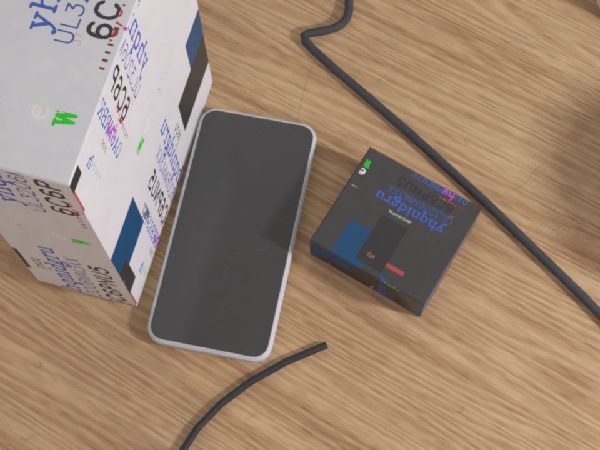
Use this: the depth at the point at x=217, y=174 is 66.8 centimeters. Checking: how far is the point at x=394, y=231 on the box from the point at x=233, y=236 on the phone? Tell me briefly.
Straight line: 9.4 centimeters.
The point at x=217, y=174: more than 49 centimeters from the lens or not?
Yes
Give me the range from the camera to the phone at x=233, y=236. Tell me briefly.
65.5 centimeters from the camera.
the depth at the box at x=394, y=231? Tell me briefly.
63.6 centimeters.
